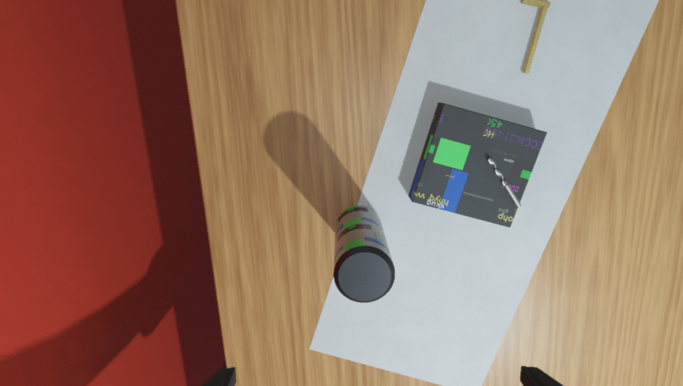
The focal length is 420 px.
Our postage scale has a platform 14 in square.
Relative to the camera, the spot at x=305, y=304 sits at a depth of 20.1 in.
